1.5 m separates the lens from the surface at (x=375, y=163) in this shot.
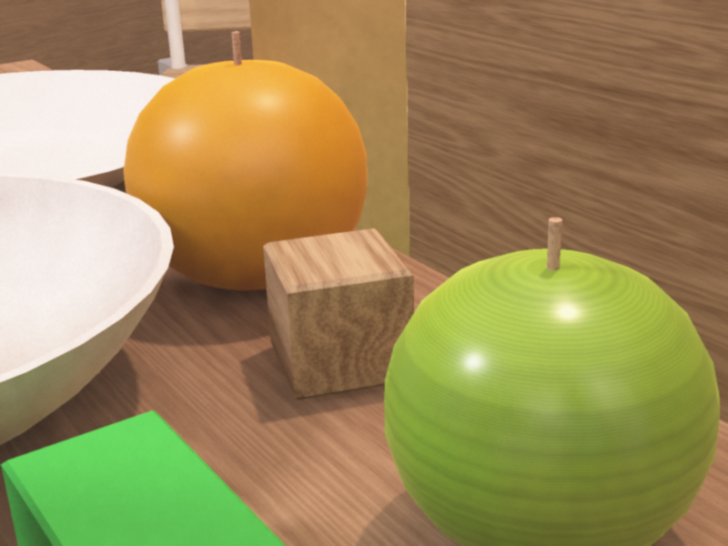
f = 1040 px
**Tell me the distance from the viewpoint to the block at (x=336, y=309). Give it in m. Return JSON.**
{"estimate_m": 0.282}

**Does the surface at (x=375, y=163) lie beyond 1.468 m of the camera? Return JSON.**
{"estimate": true}

